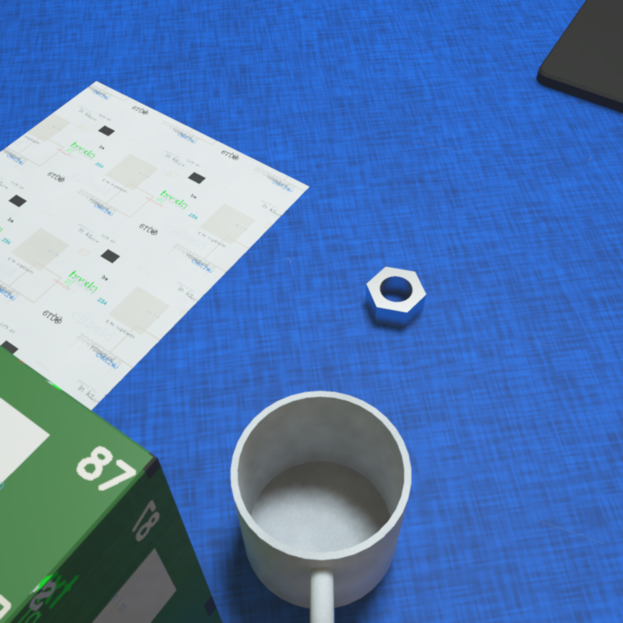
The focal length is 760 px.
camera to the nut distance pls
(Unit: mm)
482 mm

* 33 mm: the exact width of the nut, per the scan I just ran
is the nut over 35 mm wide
no

